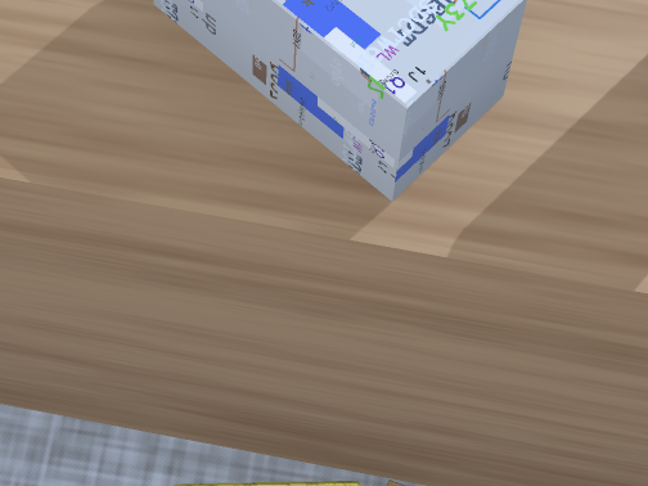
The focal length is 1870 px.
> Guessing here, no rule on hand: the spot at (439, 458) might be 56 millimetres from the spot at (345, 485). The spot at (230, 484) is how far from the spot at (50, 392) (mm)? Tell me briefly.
Roughly 102 millimetres.
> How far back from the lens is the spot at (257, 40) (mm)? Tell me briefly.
708 millimetres or so.
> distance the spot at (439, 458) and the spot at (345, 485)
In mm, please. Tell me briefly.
It comes to 47 millimetres.
